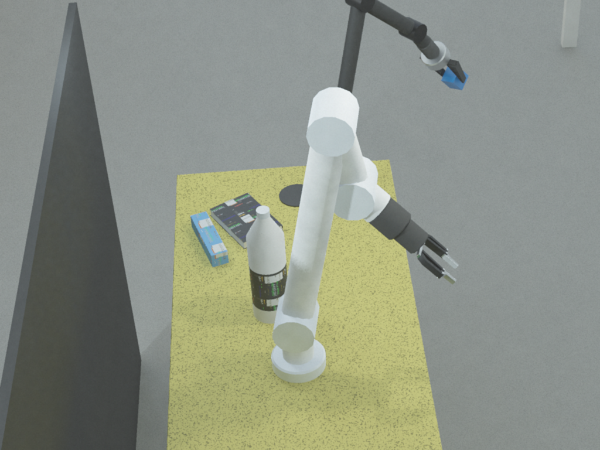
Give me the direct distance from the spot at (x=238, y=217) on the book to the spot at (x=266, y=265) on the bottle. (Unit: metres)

about 0.43 m

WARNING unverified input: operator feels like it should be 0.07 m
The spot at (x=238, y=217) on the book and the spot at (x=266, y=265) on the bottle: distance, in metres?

about 0.43 m

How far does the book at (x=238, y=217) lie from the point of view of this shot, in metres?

about 3.34 m

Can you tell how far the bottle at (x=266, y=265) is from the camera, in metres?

about 2.94 m

